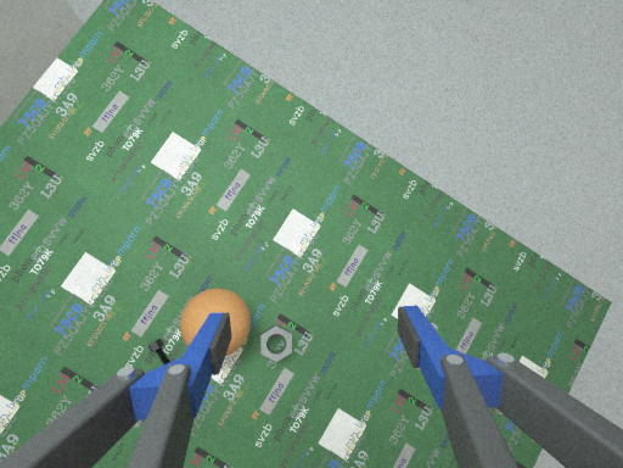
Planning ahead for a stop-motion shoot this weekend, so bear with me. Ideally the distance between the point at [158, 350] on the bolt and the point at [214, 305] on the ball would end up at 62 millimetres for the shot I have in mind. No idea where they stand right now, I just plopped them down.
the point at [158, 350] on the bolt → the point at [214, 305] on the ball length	95 millimetres.
